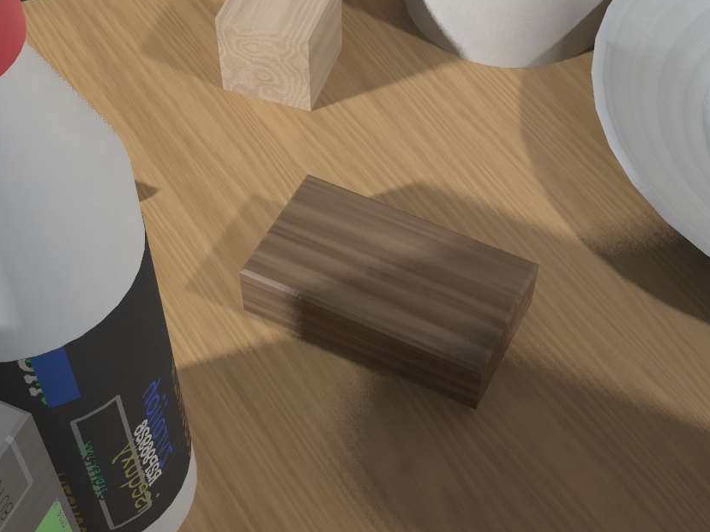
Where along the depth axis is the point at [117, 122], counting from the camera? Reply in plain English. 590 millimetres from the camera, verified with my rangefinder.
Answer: The depth of the point at [117, 122] is 590 millimetres.
